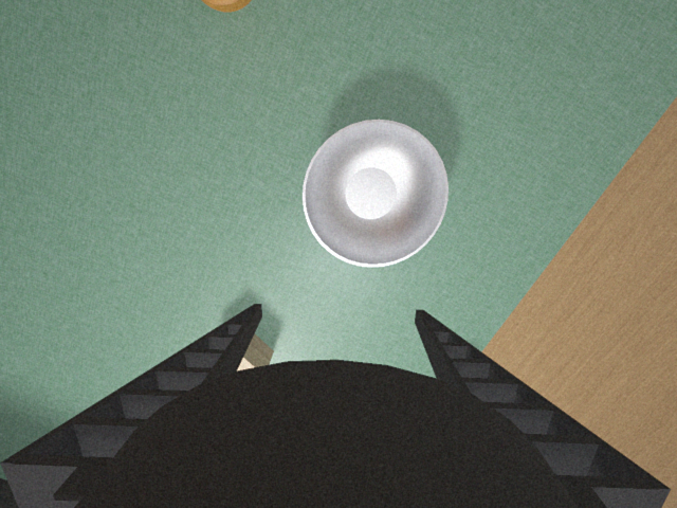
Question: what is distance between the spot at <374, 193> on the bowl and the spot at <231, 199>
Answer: 20.5 centimeters.

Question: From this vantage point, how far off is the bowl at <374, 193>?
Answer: 41.2 centimeters.

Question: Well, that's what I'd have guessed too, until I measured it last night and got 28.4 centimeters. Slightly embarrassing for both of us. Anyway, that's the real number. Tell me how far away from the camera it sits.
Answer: 28.4 centimeters.

